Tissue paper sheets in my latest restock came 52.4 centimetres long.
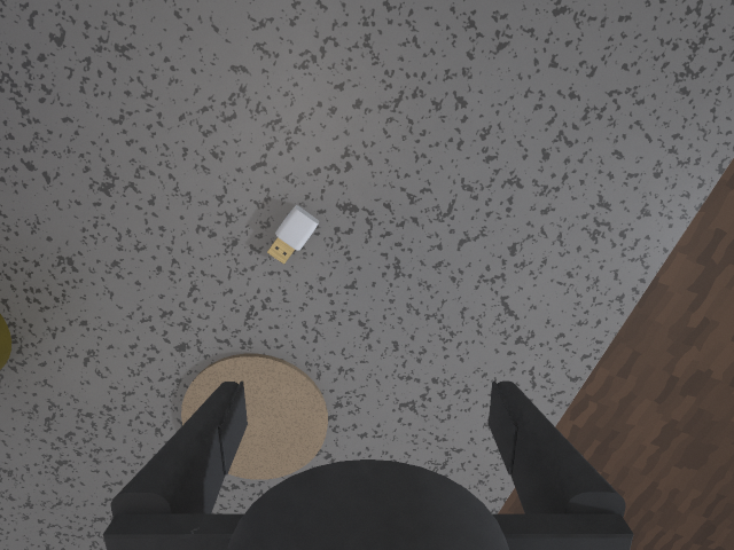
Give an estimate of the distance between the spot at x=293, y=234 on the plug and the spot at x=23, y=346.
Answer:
18.9 centimetres
